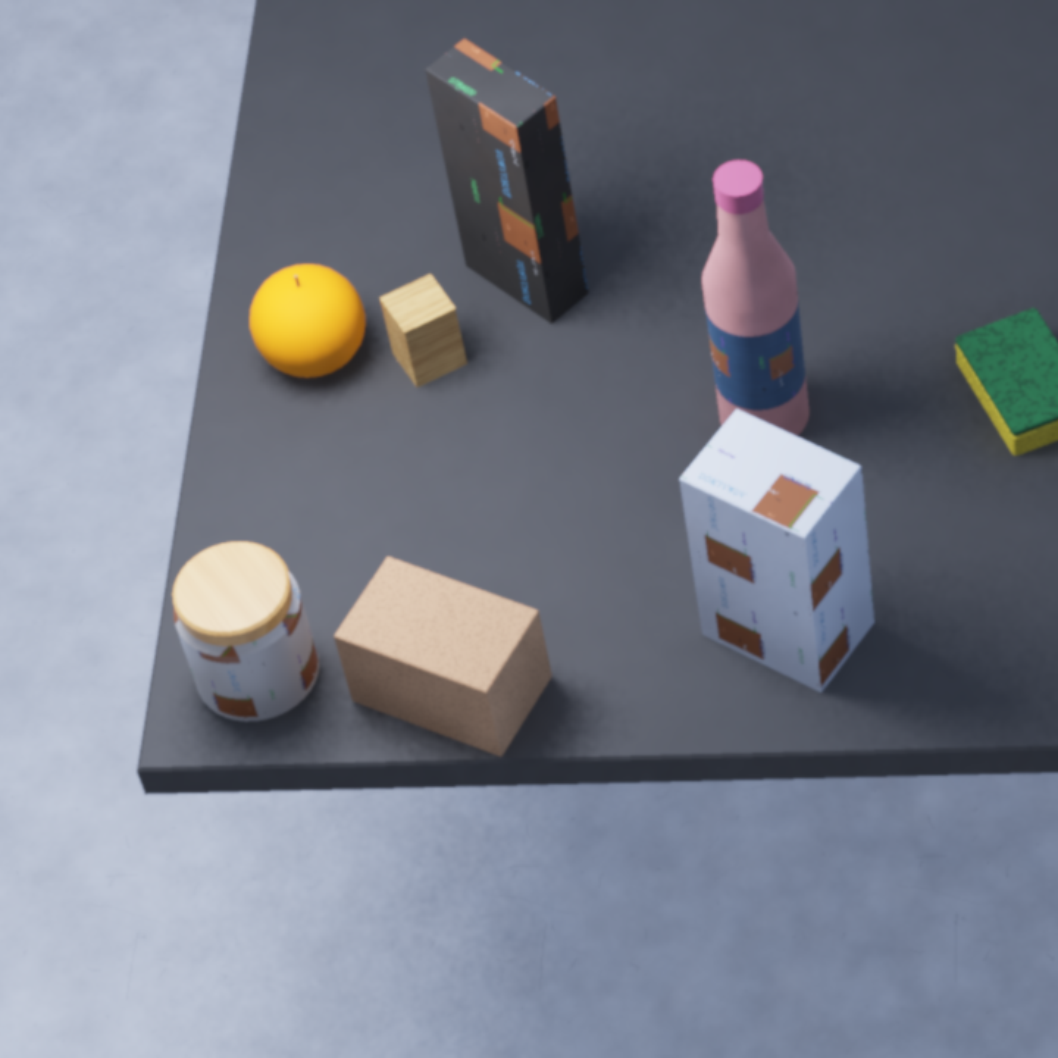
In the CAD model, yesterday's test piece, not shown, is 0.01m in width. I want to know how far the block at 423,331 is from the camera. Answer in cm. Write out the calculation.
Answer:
Actual span ≈ 4.9 cm
Endpoints: (391, 346), (456, 315)
Span in pixels = √((456 − 391)² + (346 − 315)²) = 72 px
Focal length ≈ 3600 px
Depth = focal length × actual span / span in pixels = 3600 × 4.9 / 72 = 245.0 cm
